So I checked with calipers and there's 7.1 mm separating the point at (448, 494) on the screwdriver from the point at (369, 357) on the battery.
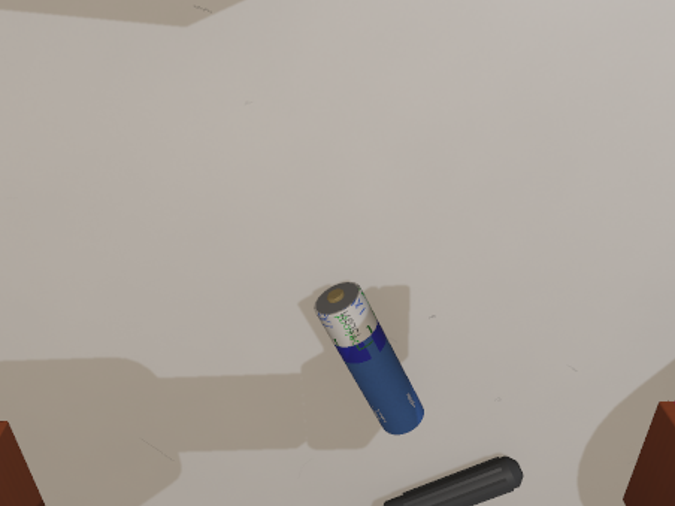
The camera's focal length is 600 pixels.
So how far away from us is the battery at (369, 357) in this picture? 16.6 centimetres
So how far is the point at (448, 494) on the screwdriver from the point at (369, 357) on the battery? About 7.1 centimetres, going by the photo. Is 7.1 mm a typo?
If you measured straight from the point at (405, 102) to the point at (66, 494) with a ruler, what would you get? 18.1 centimetres
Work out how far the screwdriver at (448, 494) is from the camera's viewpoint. 20.3 centimetres
